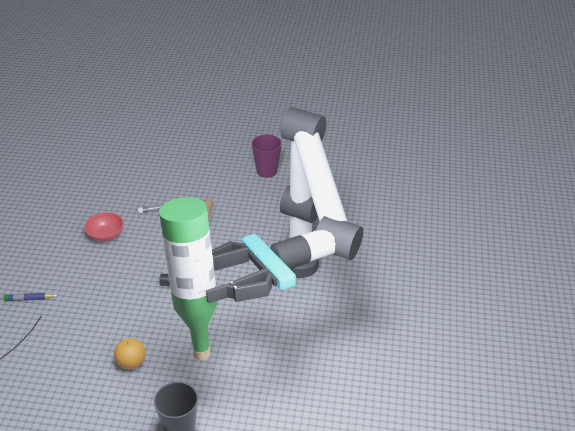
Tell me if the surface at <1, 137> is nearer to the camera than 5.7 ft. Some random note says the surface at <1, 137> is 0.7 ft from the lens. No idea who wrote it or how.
no
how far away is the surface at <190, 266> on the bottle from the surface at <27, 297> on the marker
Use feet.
2
